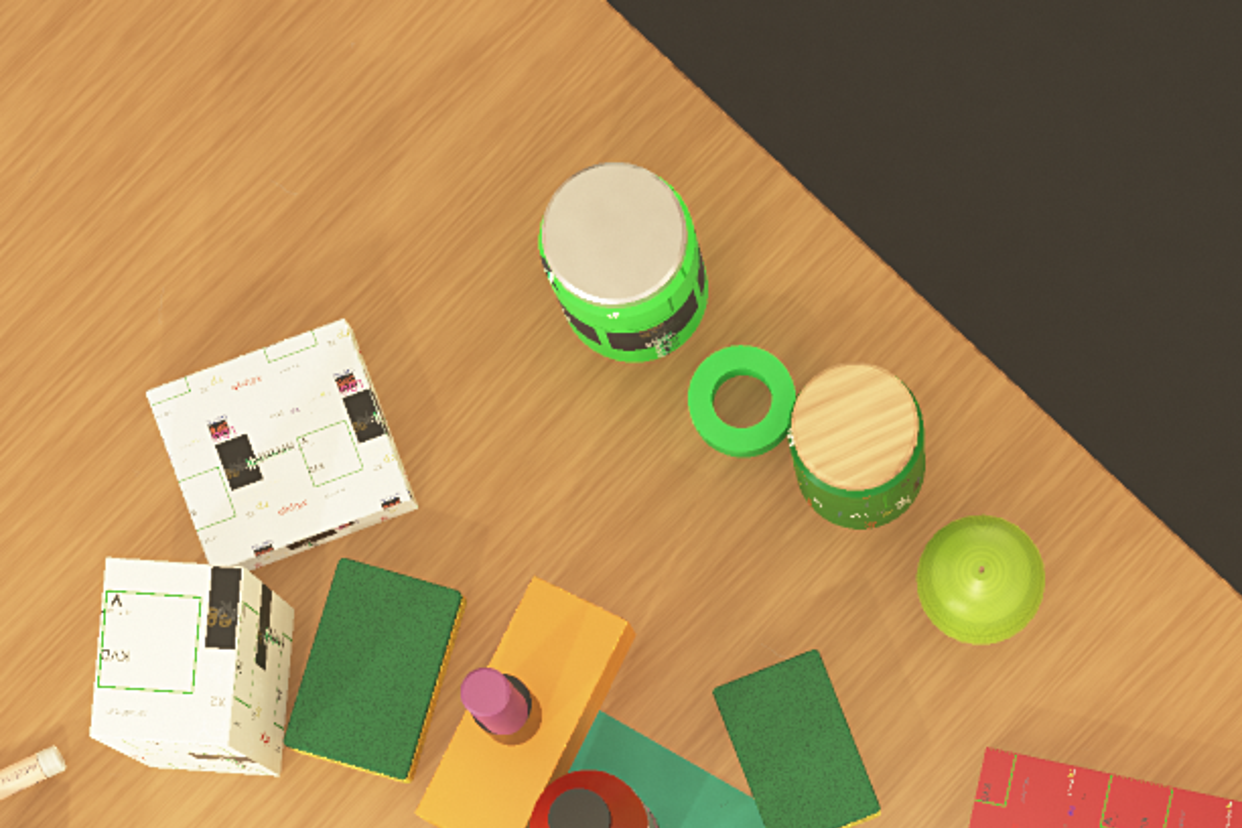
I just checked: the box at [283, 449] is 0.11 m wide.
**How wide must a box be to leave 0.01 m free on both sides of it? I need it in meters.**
0.13

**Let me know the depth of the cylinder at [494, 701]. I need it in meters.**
1.96

